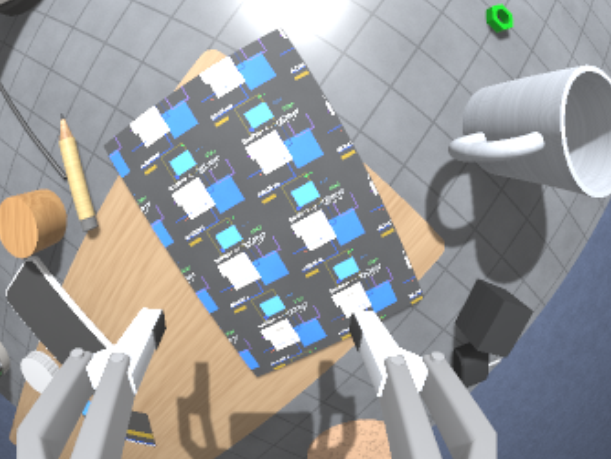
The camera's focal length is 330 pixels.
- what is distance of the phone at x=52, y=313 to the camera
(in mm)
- 222 millimeters
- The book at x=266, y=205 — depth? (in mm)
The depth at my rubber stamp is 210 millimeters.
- 209 millimeters
